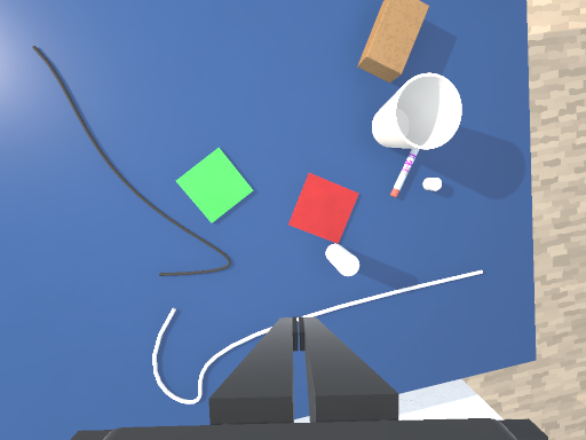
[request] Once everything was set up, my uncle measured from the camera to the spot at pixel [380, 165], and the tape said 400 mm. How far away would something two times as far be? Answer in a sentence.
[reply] That would be 800 mm.
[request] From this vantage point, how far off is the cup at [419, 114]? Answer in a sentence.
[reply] The depth is 370 mm.
